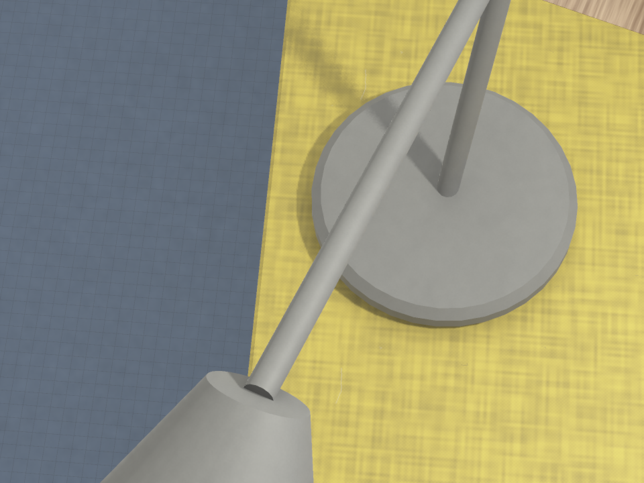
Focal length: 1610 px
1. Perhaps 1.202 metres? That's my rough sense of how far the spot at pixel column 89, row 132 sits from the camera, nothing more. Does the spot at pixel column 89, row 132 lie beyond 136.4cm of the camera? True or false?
true
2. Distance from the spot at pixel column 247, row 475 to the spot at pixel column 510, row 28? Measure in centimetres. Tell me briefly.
Approximately 43.7cm.
